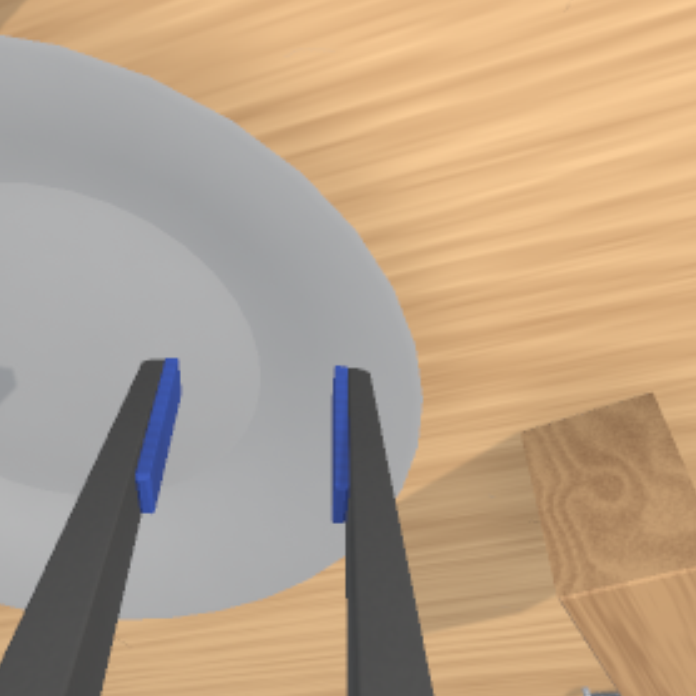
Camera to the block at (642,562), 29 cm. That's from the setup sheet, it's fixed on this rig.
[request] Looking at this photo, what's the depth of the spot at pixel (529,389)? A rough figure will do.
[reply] Roughly 34 cm.
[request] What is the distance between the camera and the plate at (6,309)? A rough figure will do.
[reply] Roughly 31 cm.
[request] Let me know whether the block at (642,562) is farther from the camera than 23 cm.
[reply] Yes.
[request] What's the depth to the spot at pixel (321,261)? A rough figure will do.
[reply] Roughly 26 cm.
